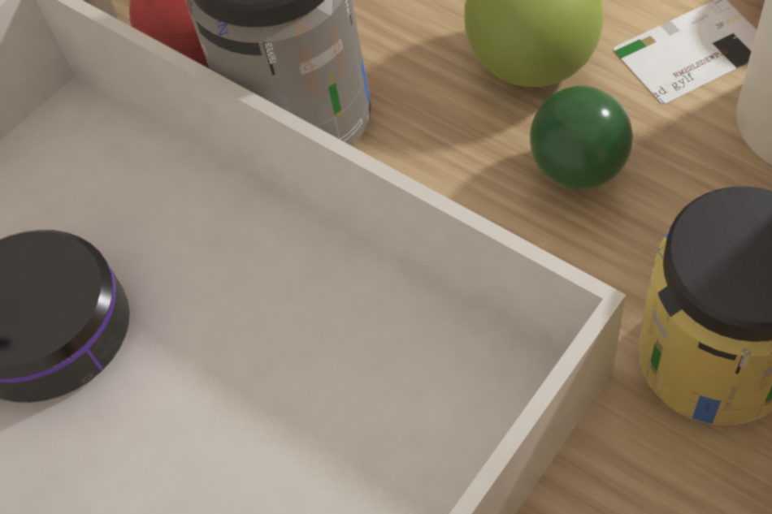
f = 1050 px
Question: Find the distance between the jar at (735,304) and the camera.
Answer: Close to 44 cm.

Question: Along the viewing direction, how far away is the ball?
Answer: I'd estimate 54.8 cm.

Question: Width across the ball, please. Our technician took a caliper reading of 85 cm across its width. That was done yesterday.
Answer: Roughly 5.5 cm. The 85 cm figure must have the wrong number or unit.

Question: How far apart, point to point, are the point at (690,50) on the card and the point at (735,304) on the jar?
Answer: 26 cm or so.

